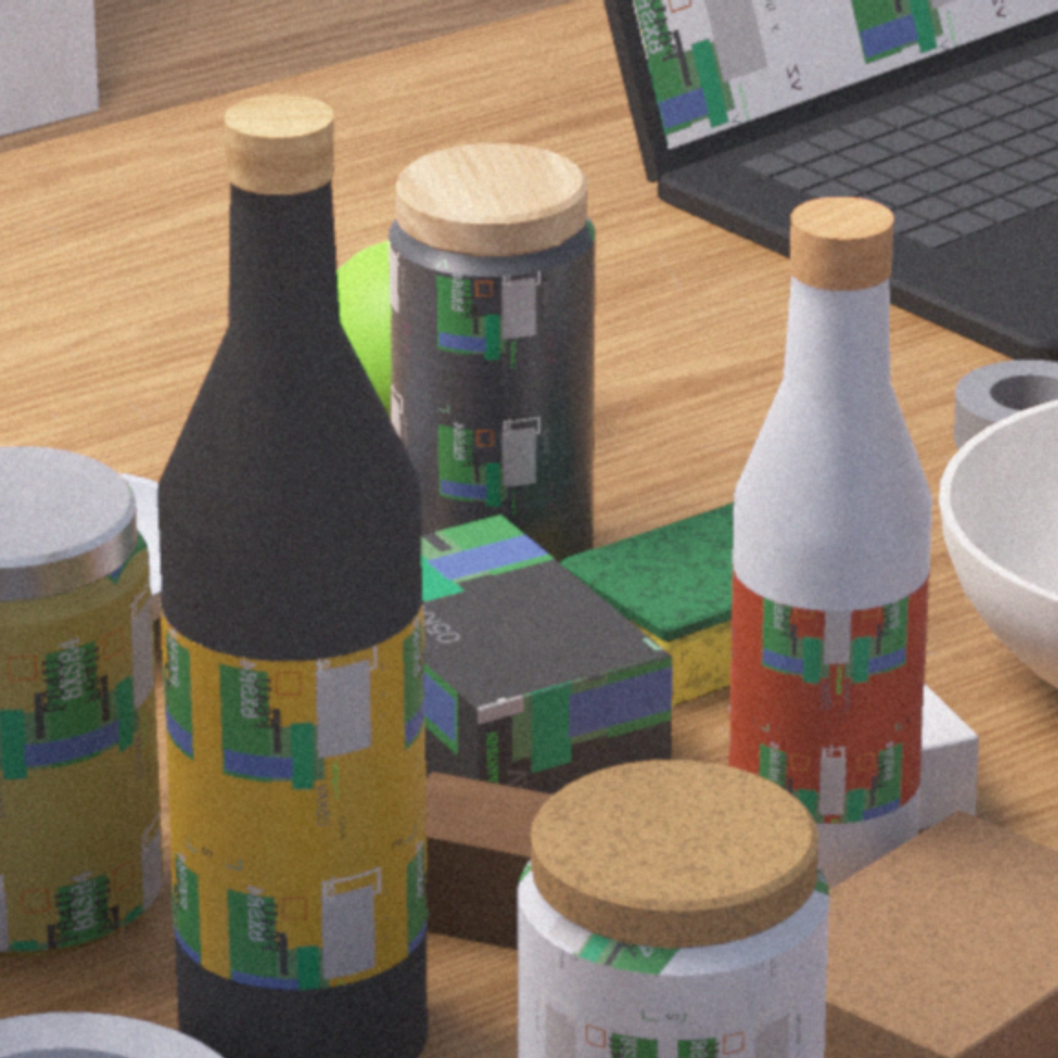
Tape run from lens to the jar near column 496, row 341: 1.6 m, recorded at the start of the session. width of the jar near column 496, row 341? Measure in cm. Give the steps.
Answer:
Distance ≈ 160.0 cm (your figure)
Edge pixels: (390, 352), (593, 353)
Size in the image = √((593 - 390)² + (353 - 352)²) = 203 px
Focal length ≈ 5040 px
Actual size = distance × size in the image / focal length = 160.0 × 203 / 5040 = 6.4 cm
